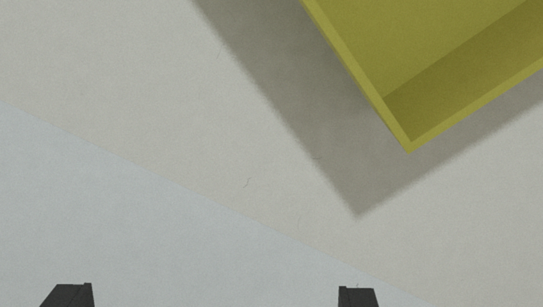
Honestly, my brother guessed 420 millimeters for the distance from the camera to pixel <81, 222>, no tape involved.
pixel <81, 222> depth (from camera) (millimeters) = 191
